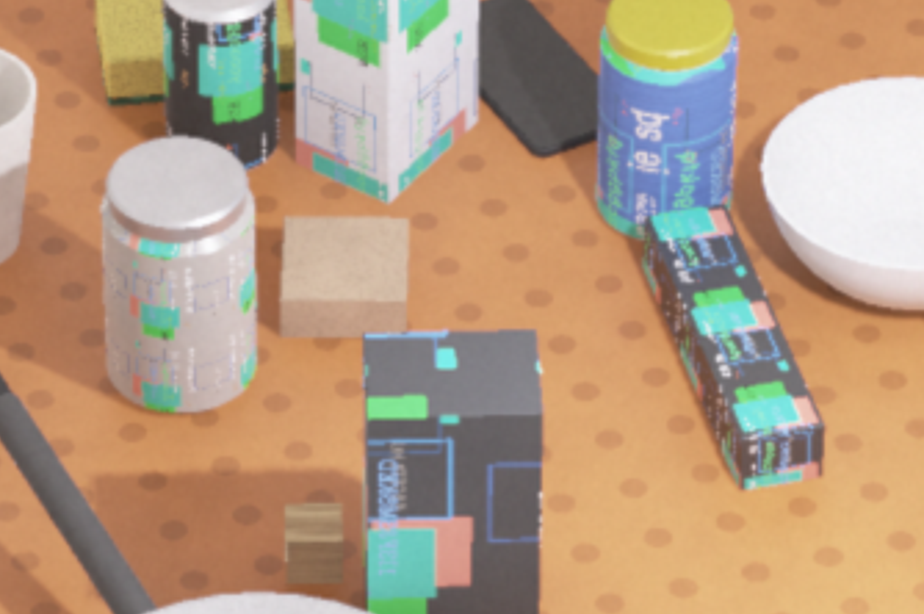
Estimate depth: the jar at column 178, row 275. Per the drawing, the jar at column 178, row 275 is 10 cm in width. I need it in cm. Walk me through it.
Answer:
Real span = 10.0 cm (as stated)
Edge pixels: (103, 278), (252, 274)
Apparent span = √((252 − 103)² + (278 − 274)²) = 149 px
Focal length ≈ 6890 px
Distance = focal length × real span / apparent span = 6890 × 10.0 / 149 = 462.4 cm
